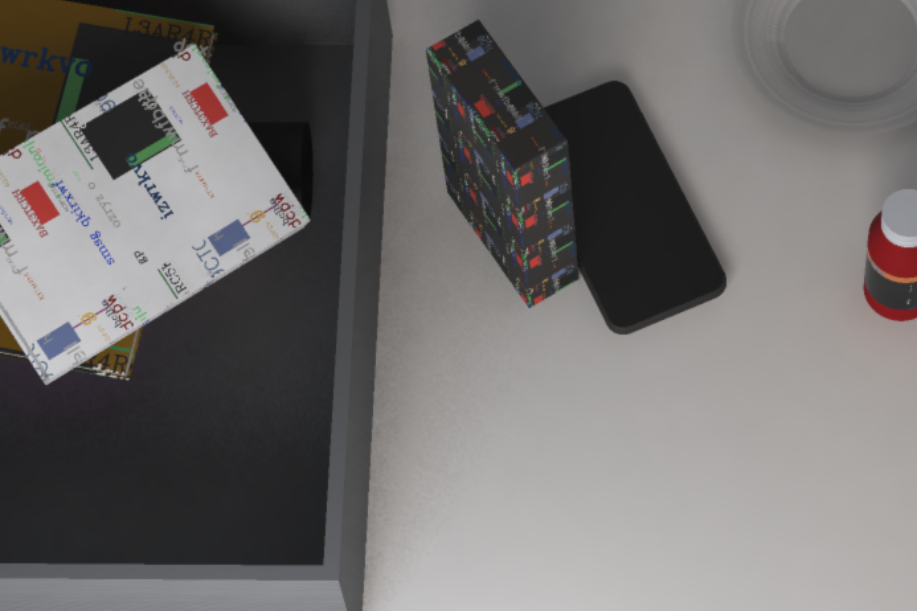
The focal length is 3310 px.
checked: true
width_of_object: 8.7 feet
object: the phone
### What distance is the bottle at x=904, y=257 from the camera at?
6.1 feet

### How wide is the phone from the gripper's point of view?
That 8.7 feet doesn't fit this picture. I'd estimate 0.2 feet.

